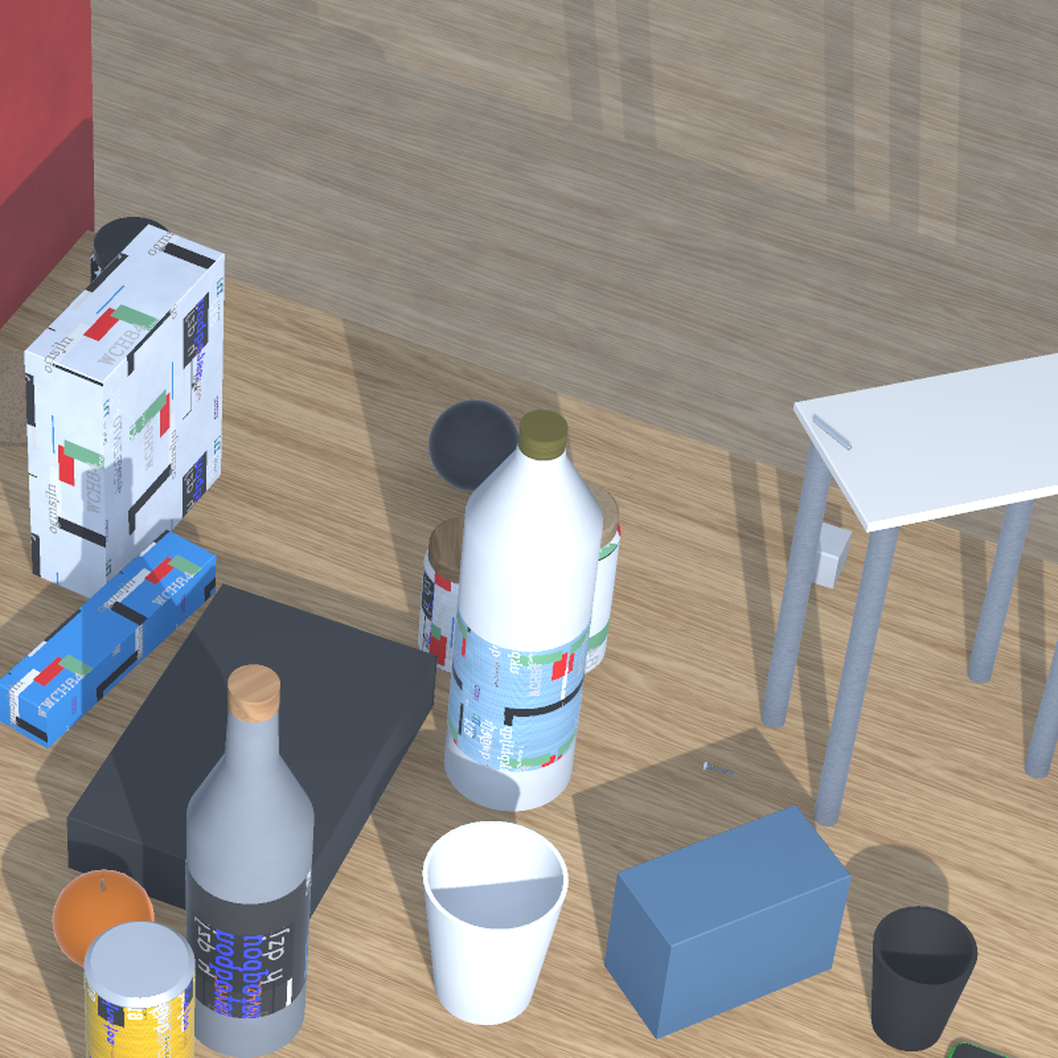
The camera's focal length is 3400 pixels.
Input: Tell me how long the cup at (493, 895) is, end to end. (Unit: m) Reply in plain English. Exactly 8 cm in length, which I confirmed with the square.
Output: It's 0.08 m long.
